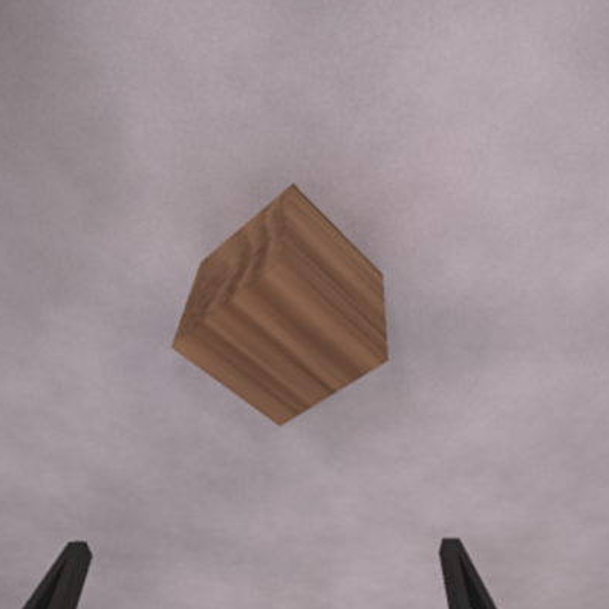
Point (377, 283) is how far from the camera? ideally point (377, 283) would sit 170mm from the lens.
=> ~186mm
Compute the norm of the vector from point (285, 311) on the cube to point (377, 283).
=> ~43mm
